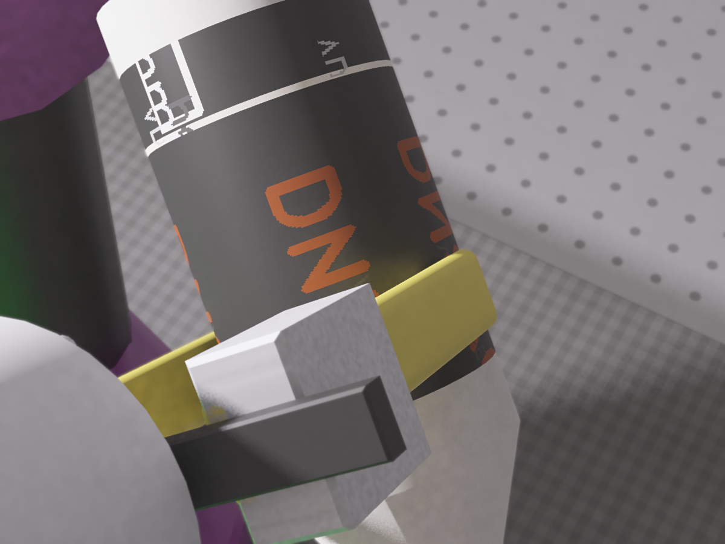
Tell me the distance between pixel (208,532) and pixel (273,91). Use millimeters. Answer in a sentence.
I get 416 mm.
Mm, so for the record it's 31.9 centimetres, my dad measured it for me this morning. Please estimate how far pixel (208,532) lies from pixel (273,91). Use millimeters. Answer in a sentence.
I get 319 mm.
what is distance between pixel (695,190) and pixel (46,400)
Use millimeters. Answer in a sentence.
I get 1157 mm.
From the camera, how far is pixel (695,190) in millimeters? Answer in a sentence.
It's 1214 mm away.
